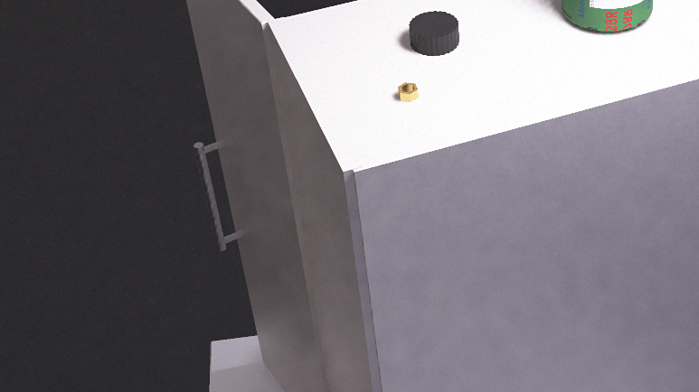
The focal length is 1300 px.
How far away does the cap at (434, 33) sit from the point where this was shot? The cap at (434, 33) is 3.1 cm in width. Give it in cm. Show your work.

Actual size ≈ 3.1 cm (given)
Edge pixels: (410, 33), (458, 33)
Apparent size = 458 − 410 = 48 px
Depth = focal length × actual size / apparent size = 1300 × 3.1 / 48 = 84.0 cm
